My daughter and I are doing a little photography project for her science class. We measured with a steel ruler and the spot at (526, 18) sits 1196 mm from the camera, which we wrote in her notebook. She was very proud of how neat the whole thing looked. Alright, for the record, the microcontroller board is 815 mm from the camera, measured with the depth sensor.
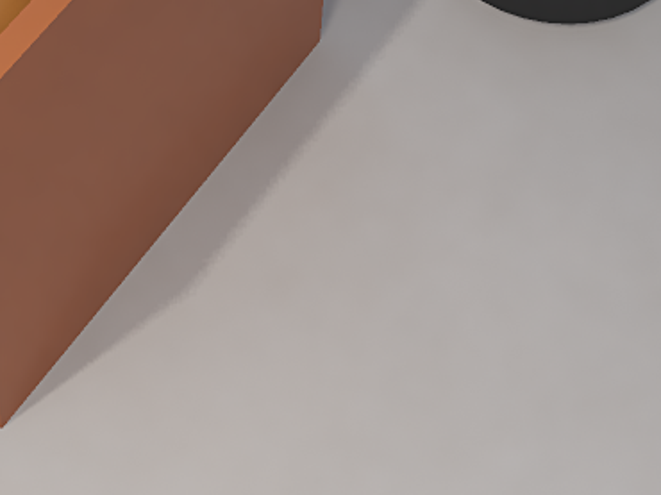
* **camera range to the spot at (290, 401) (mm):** 1070
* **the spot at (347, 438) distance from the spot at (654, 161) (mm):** 211
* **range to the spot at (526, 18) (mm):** 1196
